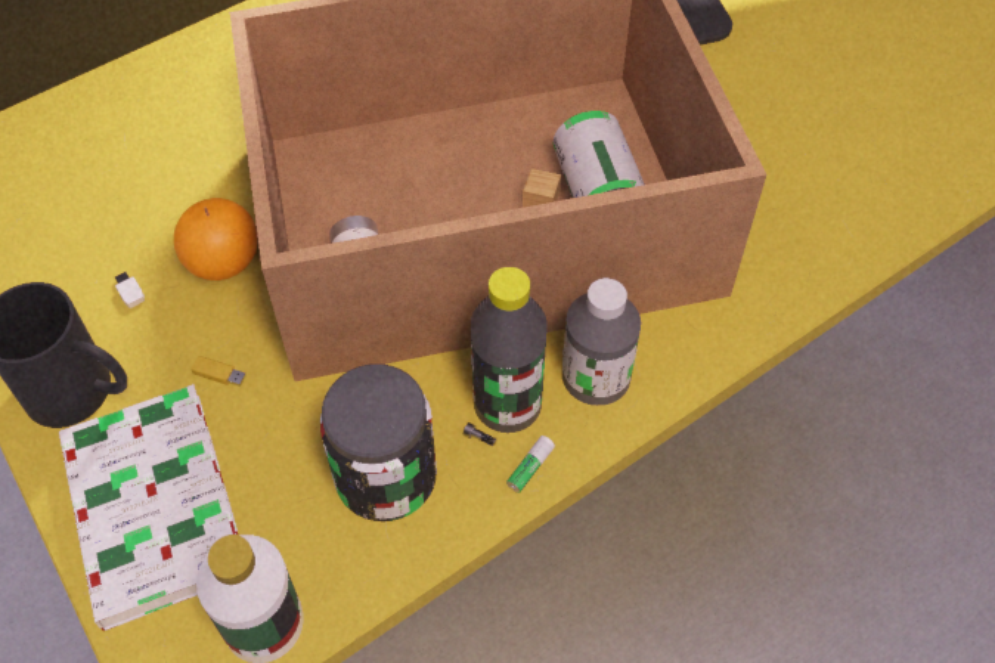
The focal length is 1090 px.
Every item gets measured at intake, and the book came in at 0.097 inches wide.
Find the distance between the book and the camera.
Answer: 34.4 inches
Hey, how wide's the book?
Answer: 0.097 inches can't be right. It looks like about 4.6 inches.
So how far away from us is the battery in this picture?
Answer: 34.9 inches
